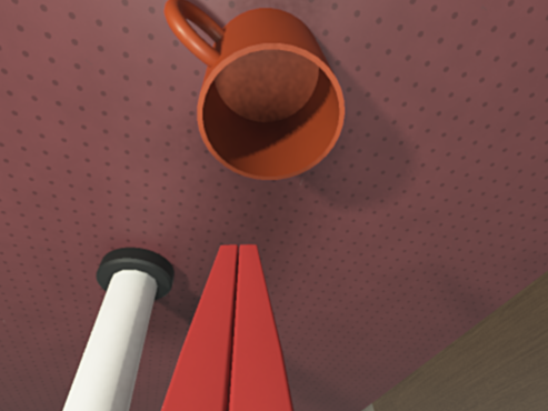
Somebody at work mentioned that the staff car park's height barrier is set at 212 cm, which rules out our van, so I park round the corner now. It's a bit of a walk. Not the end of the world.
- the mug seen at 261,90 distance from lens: 27 cm
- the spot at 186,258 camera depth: 41 cm
